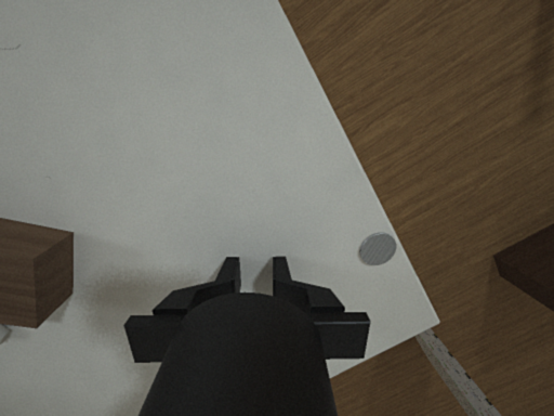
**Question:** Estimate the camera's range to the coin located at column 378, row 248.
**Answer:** Approximately 145 mm

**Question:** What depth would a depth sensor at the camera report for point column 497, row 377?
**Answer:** Approximately 1682 mm

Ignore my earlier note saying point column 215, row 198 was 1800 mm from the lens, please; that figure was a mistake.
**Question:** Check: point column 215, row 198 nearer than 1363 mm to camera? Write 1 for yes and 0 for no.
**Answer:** 1

